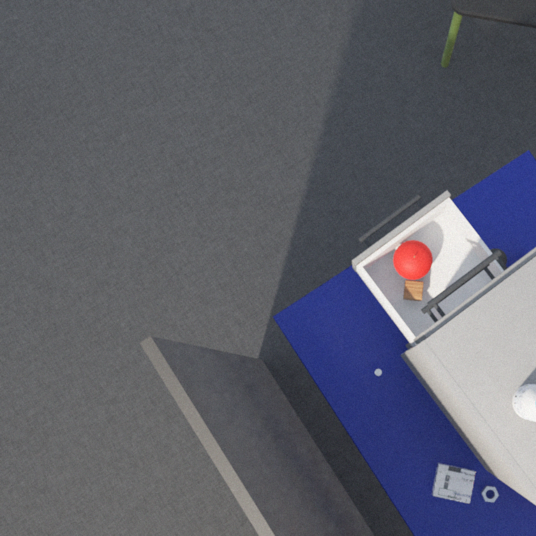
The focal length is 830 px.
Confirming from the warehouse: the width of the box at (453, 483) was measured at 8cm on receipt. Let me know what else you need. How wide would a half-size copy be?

4cm

